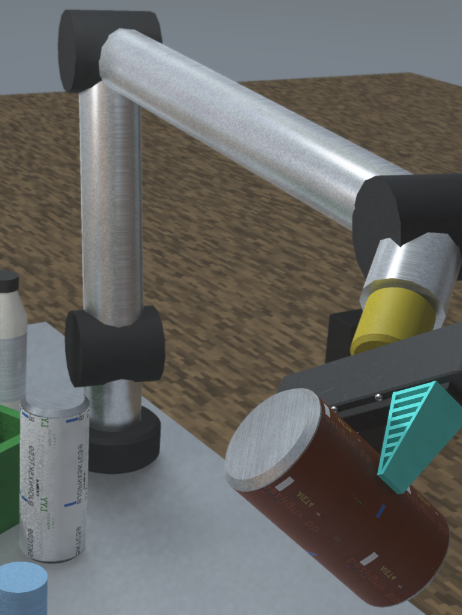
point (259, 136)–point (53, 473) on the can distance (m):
0.3
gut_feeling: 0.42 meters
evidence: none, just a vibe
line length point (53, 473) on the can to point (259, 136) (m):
0.3
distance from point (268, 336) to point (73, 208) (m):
1.22
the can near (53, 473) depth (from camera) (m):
0.96
